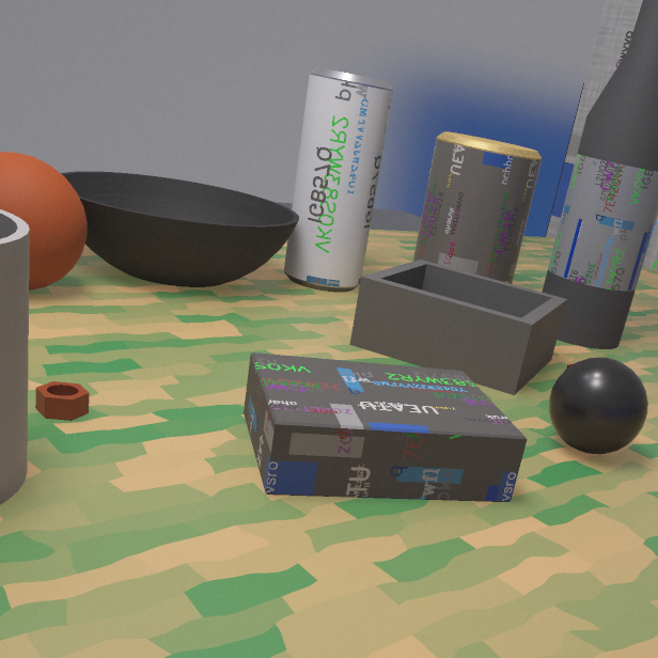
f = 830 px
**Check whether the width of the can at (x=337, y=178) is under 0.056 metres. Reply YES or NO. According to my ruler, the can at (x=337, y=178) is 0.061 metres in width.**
NO

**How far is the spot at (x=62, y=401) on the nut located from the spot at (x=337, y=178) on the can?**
About 0.334 metres

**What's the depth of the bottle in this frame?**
About 0.603 metres

